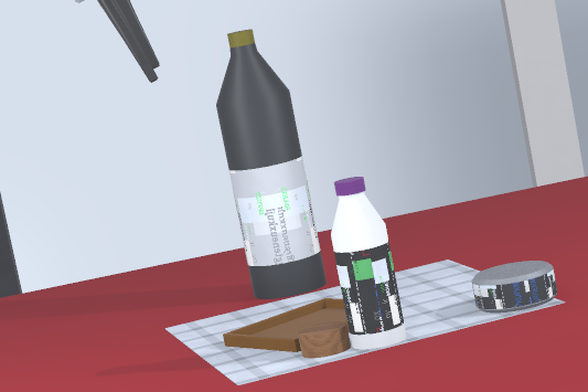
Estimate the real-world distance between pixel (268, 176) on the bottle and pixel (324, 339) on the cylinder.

Looks like 0.38 meters.

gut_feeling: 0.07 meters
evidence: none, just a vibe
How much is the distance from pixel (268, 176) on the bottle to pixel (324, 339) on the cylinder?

Estimated: 0.38 meters.

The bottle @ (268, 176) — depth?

It's about 2.35 meters away.

